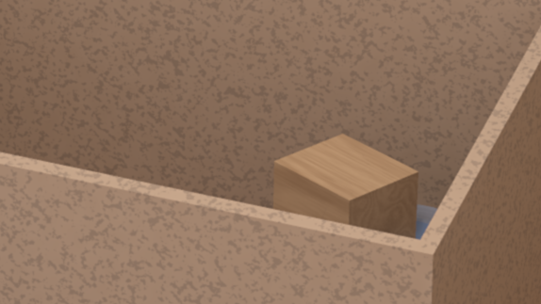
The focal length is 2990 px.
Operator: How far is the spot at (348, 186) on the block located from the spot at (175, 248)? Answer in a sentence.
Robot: The distance is about 12 cm.
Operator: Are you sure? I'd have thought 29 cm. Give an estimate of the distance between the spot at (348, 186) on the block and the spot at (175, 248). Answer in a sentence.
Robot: They're about 12 cm apart.
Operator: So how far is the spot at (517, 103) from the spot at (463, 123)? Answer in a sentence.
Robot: I get 12 cm.
